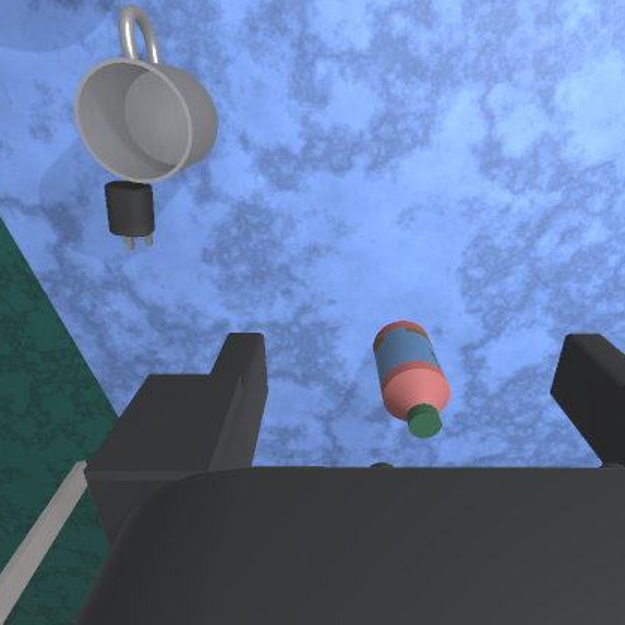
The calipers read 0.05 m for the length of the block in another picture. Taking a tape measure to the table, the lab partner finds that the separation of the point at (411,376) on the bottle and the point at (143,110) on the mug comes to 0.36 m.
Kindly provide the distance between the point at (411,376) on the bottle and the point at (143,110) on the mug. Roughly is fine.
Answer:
0.36 m
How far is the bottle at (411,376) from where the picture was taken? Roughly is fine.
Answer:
approx. 0.41 m
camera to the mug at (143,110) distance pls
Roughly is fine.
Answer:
approx. 0.39 m
